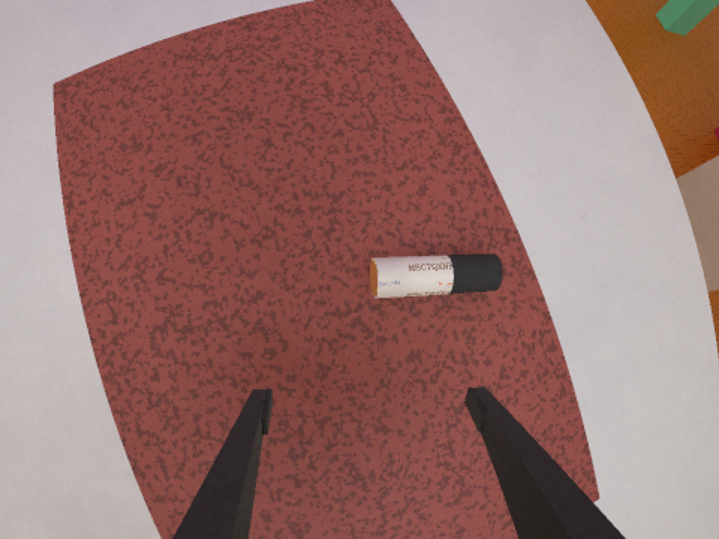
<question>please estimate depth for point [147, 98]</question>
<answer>Roughly 9 inches</answer>
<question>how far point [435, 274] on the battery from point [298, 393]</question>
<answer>Roughly 3.6 inches</answer>
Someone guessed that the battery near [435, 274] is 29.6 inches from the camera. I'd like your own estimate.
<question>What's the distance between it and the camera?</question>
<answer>Roughly 8.3 inches</answer>
